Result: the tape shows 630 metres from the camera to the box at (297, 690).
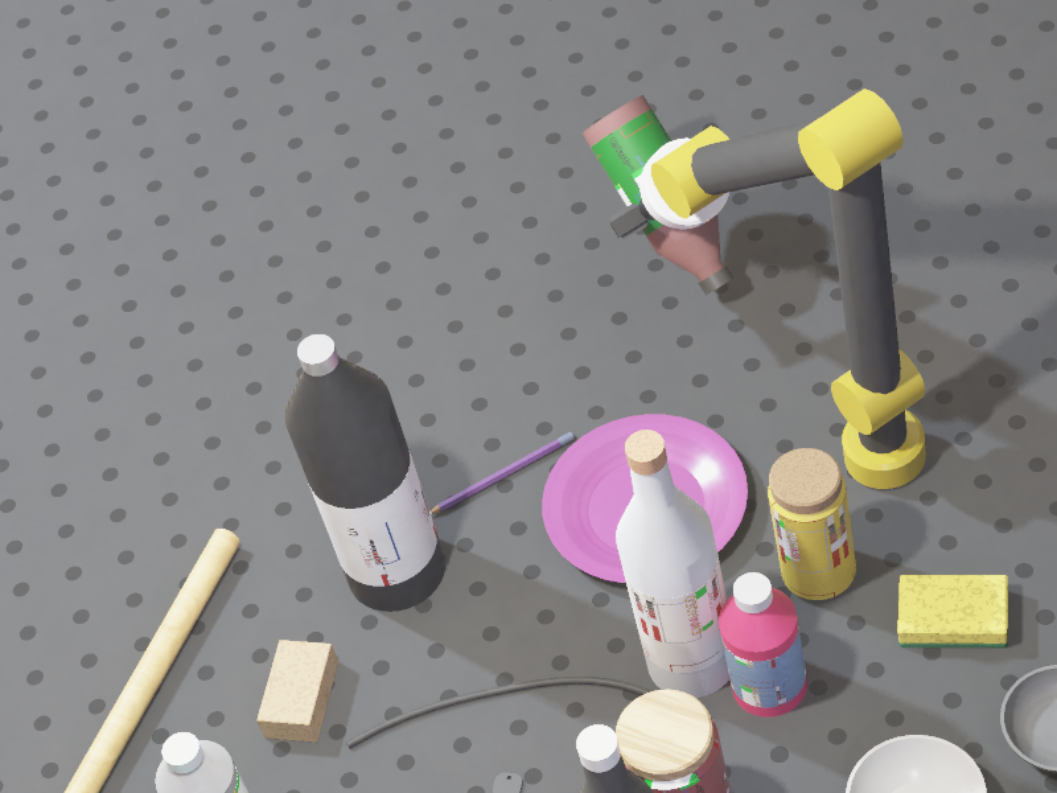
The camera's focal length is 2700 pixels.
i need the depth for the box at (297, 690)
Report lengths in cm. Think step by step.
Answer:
630 metres can't be right, so I'll go by the picture.
Actual size ≈ 8.6 cm
Opposite edges: (284, 739), (310, 642)
Size in the image = √((310 - 284)² + (739 - 642)²) = 100 px
Distance = focal length × actual size / size in the image = 2700 × 8.6 / 100 = 232.2 cm
